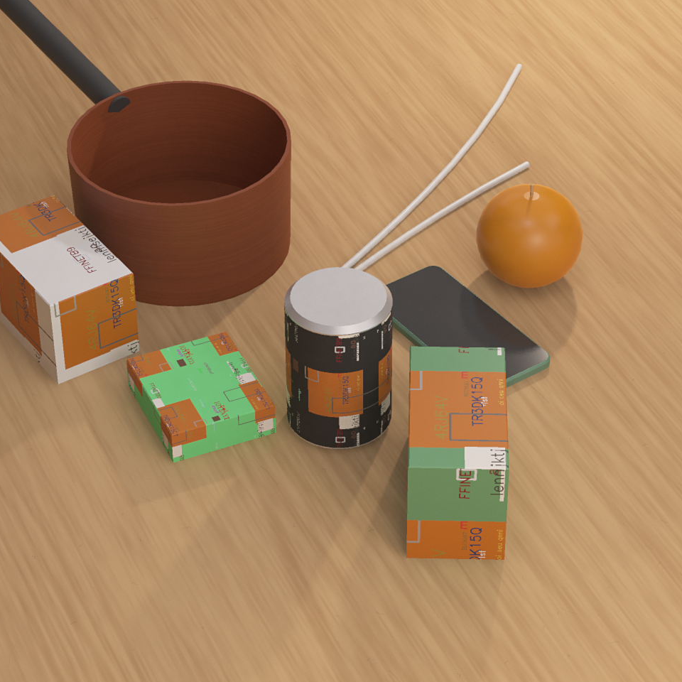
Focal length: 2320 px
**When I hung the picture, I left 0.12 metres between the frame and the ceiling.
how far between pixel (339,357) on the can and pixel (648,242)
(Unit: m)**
I'd say 0.36 metres.

